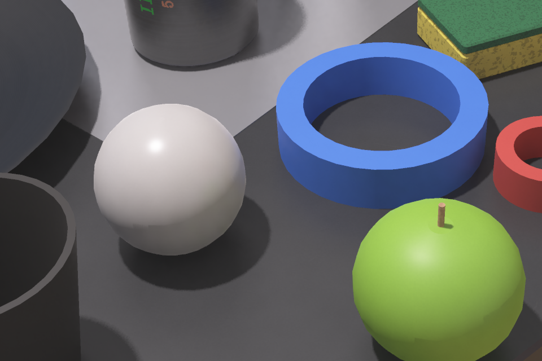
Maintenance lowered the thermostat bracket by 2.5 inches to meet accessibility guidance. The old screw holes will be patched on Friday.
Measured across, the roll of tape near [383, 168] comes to 3.9 inches.
